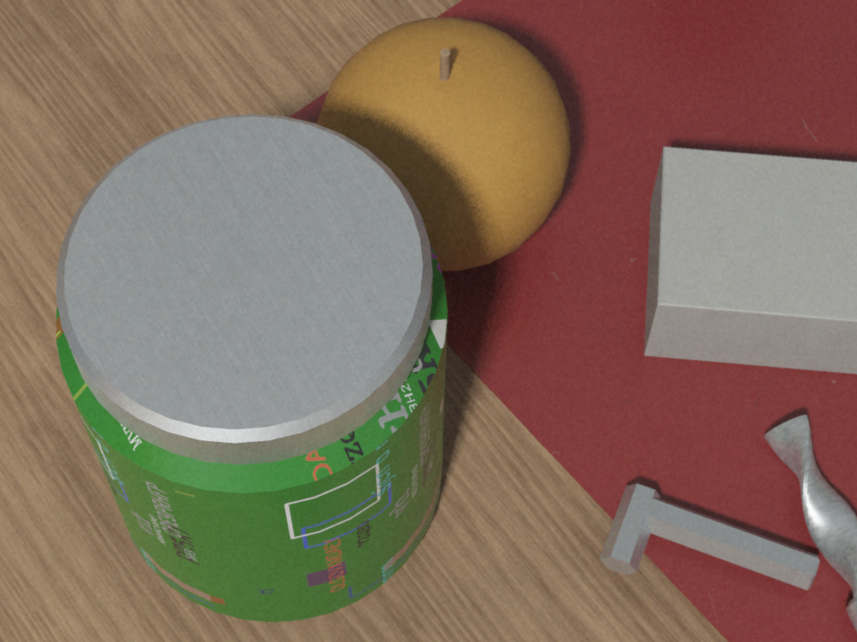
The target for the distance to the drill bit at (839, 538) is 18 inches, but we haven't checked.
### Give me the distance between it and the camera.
17.2 inches.

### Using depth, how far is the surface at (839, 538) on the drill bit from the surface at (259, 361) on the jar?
6.8 inches.

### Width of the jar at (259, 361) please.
3.2 inches.

